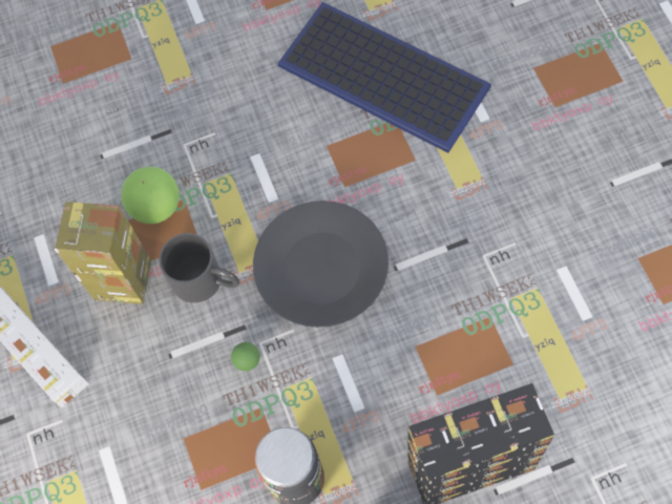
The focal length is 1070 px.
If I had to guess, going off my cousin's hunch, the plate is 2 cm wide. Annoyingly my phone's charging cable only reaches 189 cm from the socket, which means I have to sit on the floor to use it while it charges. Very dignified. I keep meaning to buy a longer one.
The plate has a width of 19 cm.
